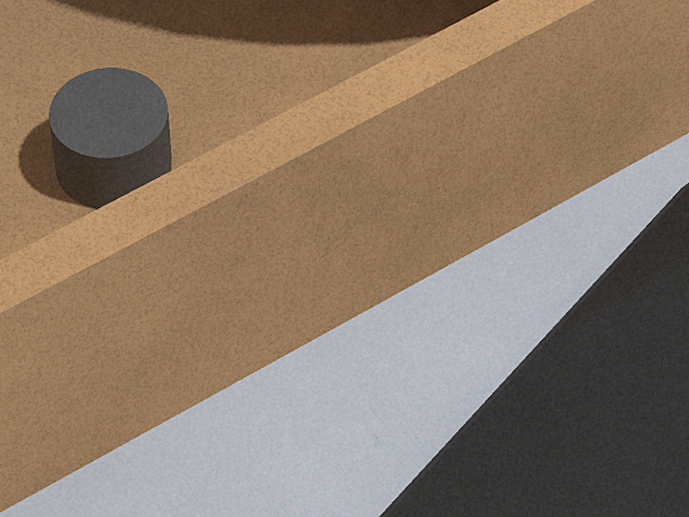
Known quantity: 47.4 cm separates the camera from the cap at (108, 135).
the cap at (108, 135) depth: 47.4 cm
